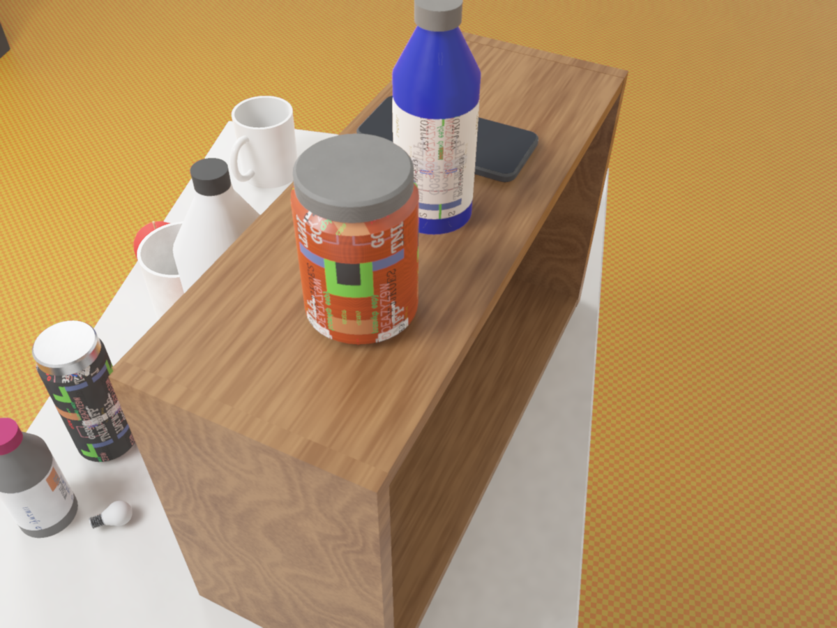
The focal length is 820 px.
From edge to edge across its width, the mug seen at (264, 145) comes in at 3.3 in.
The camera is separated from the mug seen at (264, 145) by 42.5 in.
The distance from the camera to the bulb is 29.8 in.
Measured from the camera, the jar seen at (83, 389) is 29 in away.
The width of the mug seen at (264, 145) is 3.3 in.
